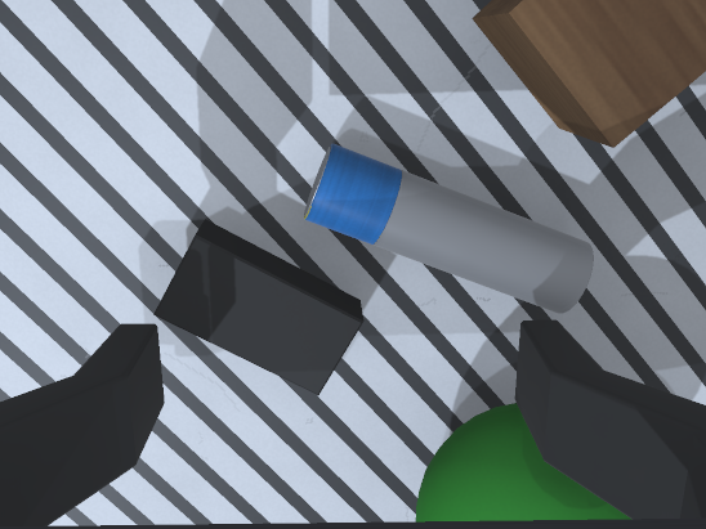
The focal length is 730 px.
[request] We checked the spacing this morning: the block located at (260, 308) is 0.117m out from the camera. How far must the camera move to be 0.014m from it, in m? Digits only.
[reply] 0.103
